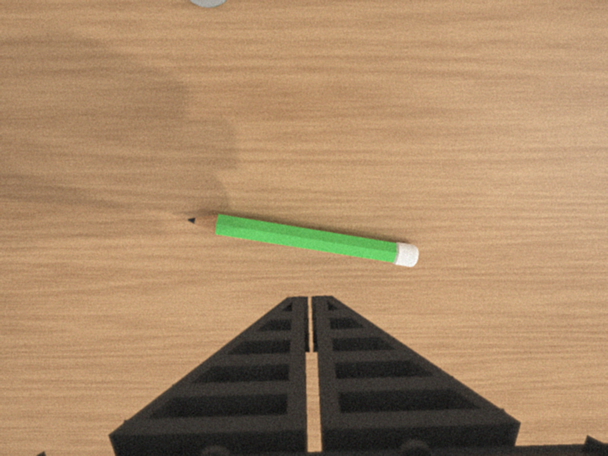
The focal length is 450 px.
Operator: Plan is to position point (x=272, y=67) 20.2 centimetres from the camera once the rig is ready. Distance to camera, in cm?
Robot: 14.7 centimetres
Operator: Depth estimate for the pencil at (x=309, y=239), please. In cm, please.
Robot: 16.7 centimetres
